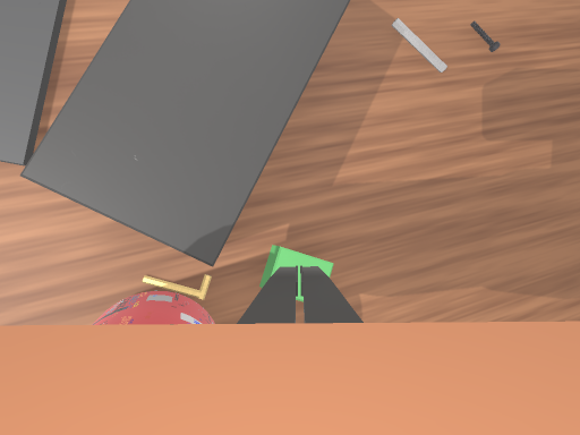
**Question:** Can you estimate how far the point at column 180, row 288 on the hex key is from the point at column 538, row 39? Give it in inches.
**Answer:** approx. 13 in

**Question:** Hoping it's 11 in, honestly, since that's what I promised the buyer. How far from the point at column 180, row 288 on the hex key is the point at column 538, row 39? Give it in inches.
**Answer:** approx. 13 in

